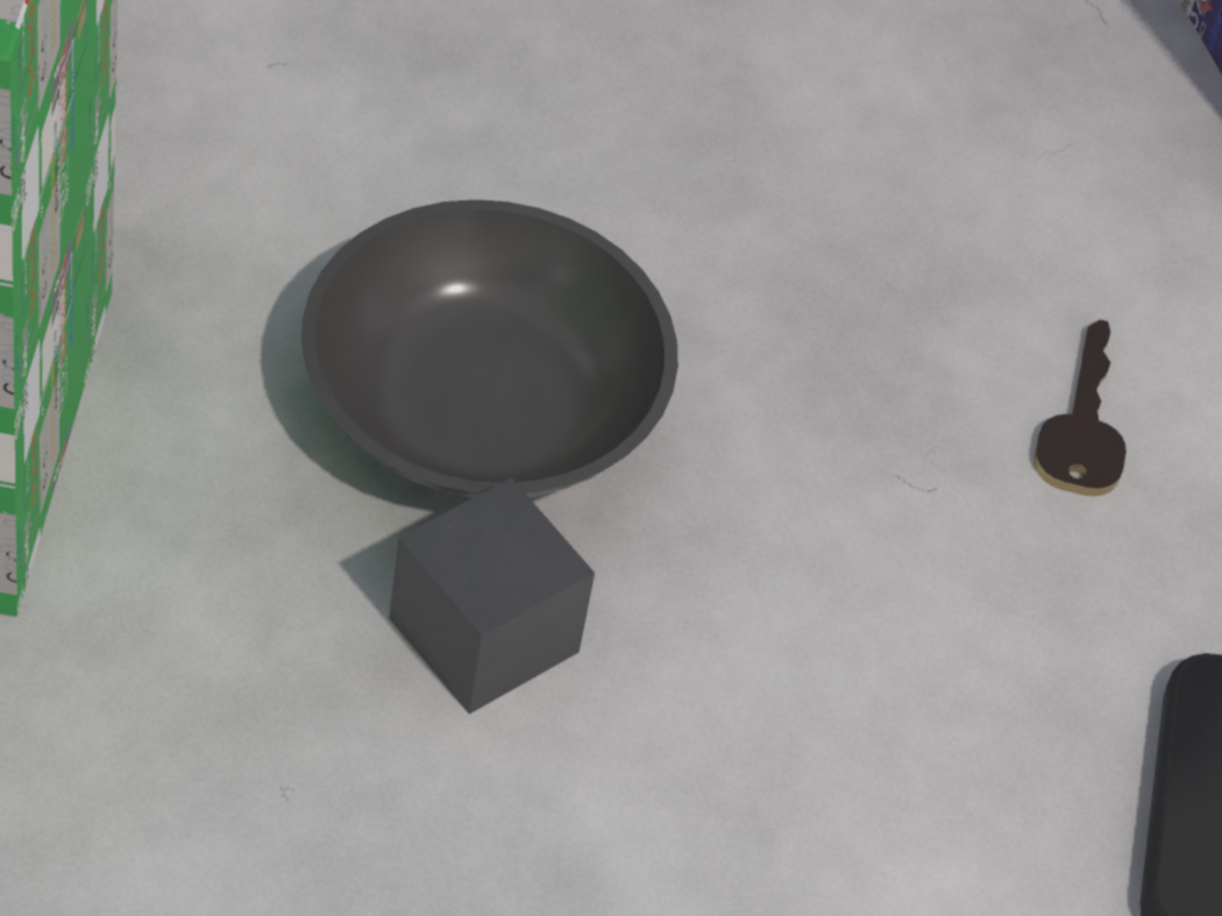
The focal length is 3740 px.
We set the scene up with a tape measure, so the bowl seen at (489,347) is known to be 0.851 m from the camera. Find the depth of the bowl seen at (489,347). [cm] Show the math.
Depth ≈ 85.1 cm (from the question)
No estimate is needed, so the answer is 85.1 cm.
